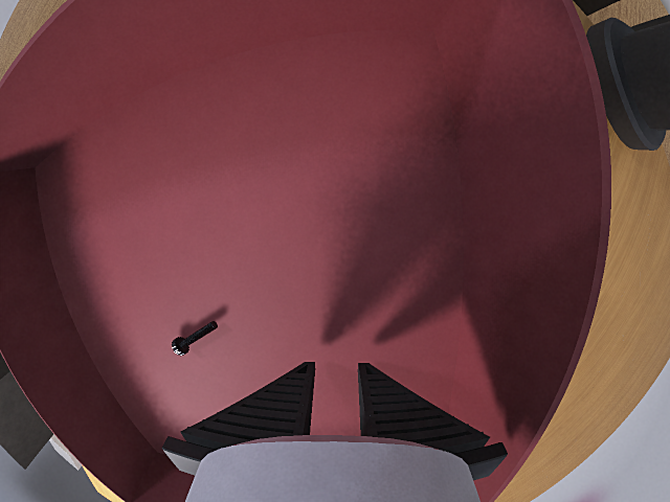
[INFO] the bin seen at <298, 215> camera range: 10.1 centimeters
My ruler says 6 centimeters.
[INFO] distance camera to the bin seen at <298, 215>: 6 centimeters
